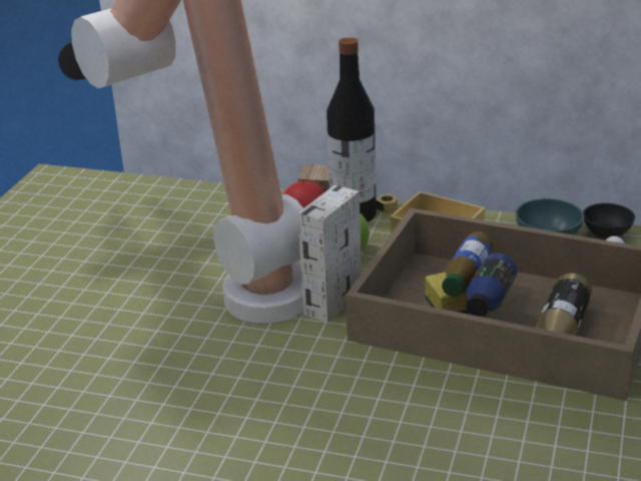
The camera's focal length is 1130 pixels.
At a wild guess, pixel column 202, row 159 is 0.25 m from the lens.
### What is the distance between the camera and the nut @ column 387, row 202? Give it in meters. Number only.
1.86

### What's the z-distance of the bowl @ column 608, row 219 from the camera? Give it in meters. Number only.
1.8

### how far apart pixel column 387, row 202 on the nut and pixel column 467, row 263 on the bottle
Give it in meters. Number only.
0.33

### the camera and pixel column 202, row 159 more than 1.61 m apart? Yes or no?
Yes.

